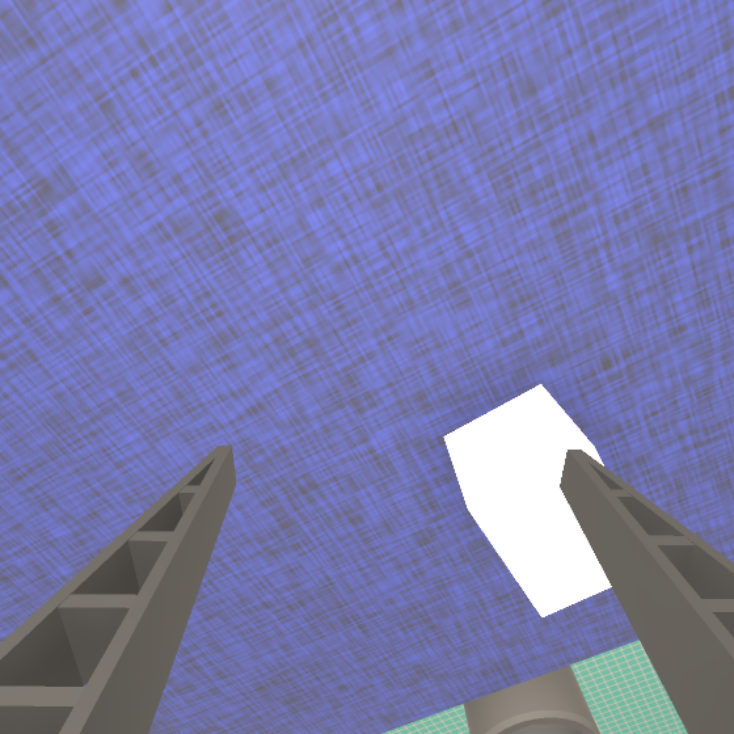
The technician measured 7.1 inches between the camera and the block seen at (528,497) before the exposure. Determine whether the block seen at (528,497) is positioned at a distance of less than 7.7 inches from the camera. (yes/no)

yes

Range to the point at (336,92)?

6.8 inches

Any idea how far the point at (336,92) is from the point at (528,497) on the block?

6.4 inches

